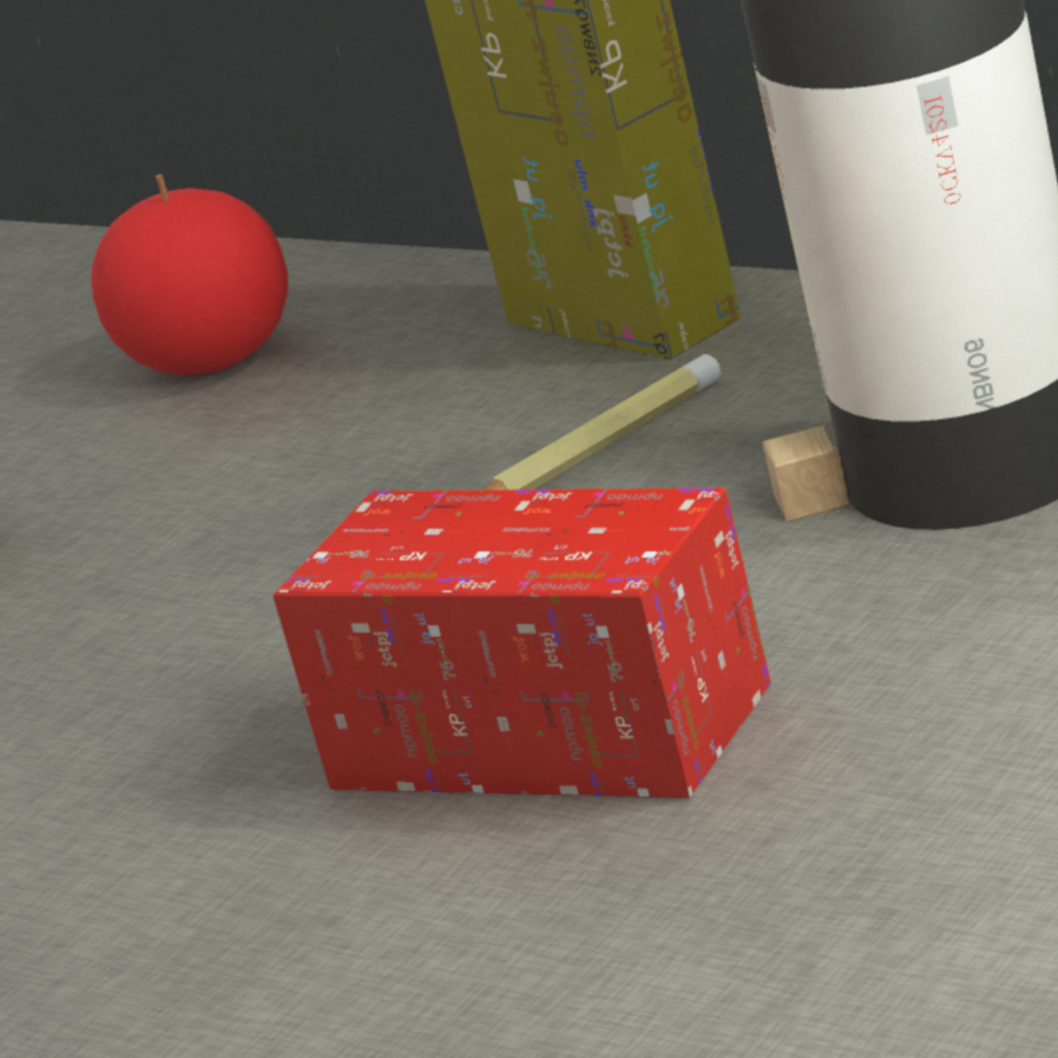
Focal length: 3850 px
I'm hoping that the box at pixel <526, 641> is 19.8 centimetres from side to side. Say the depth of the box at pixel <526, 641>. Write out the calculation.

Real size ~ 9.3 cm
Edges: (520, 490), (523, 794)
Size in pixels = sqrt((523 - 520)**2 + (794 - 490)**2) = 304 px
Distance = focal length * real size / size in pixels = 3850 * 9.3 / 304 = 117.8 cm
